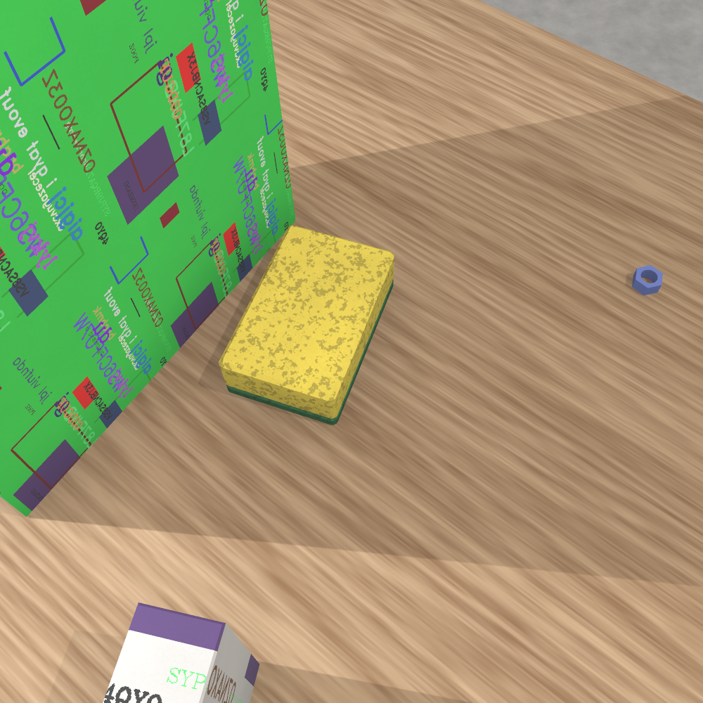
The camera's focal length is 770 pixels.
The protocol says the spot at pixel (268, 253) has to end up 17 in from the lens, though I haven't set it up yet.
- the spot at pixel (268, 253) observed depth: 16 in.
